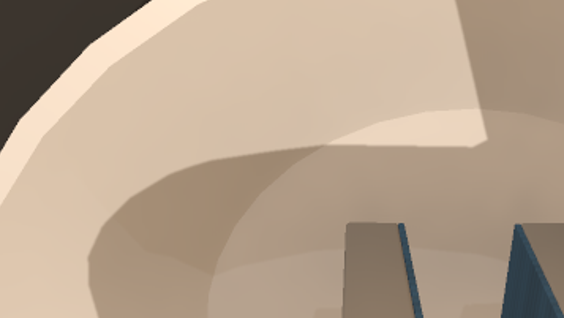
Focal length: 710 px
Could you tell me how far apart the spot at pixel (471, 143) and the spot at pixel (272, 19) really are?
3.9 cm
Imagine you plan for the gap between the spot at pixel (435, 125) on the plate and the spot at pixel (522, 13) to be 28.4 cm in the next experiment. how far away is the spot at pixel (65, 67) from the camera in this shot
10.4 cm
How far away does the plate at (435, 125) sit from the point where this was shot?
9.9 cm
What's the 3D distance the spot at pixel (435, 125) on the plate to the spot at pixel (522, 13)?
2.3 cm
